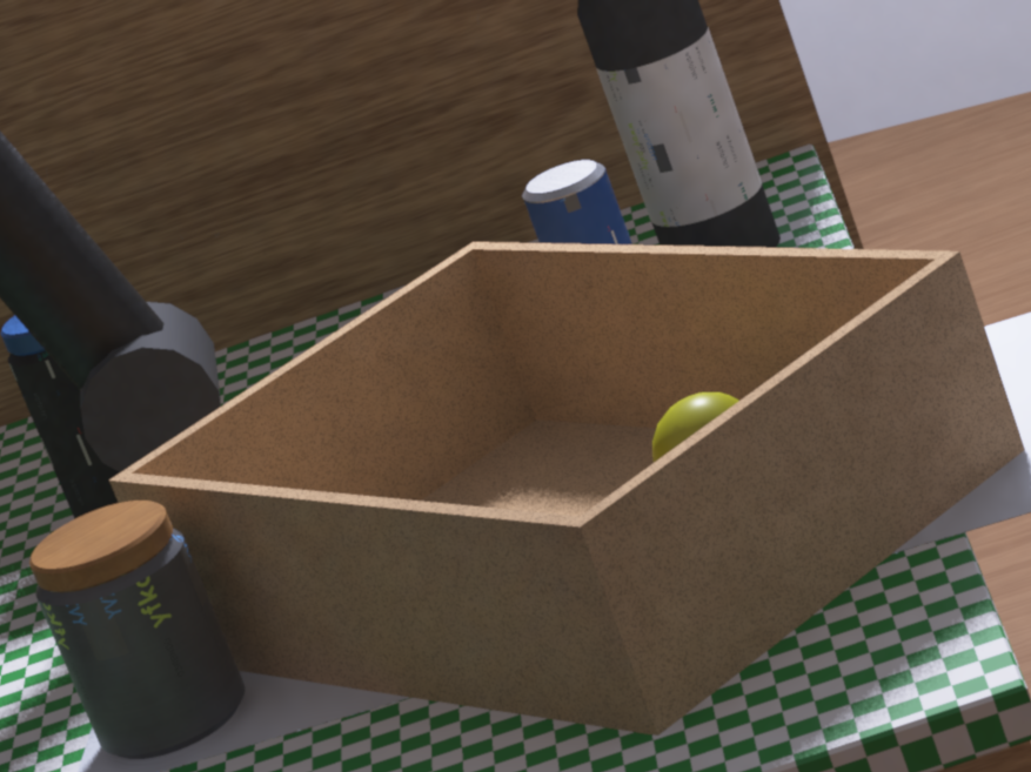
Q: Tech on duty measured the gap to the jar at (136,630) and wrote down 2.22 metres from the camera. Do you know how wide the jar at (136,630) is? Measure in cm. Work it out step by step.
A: Distance ≈ 222.0 cm (as stated)
Edge pixels: (64, 660), (208, 600)
Size in the image = √((208 - 64)² + (660 - 600)²) = 156 px
Focal length ≈ 4070 px
Physical size = distance · size in the image / focal length = 222.0 · 156 / 4070 = 8.5 cm
